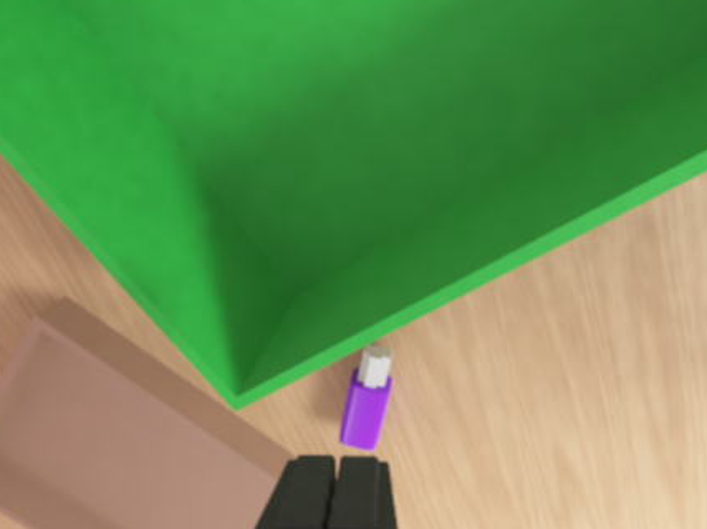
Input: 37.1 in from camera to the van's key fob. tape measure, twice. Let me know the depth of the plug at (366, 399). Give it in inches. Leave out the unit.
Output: 7.9
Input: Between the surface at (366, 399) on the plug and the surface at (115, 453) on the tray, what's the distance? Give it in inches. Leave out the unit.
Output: 5.9
